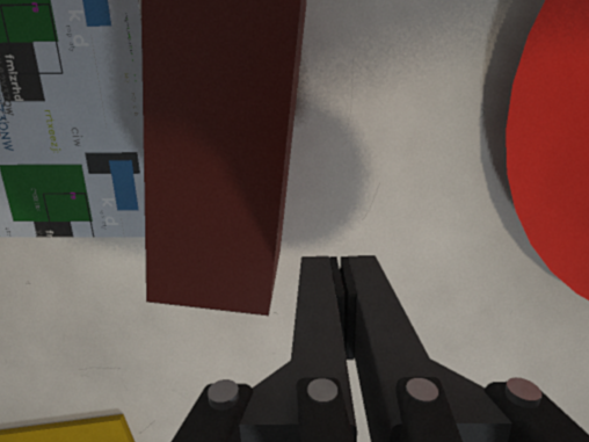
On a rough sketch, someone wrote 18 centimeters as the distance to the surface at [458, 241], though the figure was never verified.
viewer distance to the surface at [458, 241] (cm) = 16
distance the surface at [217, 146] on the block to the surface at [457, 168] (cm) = 9.8
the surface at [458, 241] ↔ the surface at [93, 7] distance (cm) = 16.7
